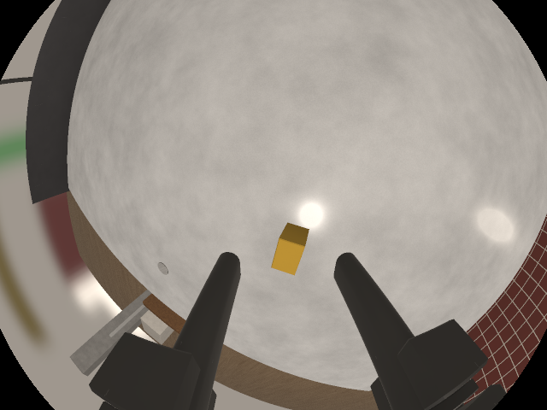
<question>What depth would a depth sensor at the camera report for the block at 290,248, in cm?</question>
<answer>The camera is 12.4 centimeters from the block at 290,248.</answer>
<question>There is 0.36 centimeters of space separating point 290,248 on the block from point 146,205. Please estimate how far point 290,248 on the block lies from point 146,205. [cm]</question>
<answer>Roughly 18.8 centimeters. The 0.36 centimeters figure must have the wrong number or unit.</answer>
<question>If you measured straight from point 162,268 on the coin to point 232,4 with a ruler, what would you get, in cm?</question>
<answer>It's about 33.1 centimeters.</answer>
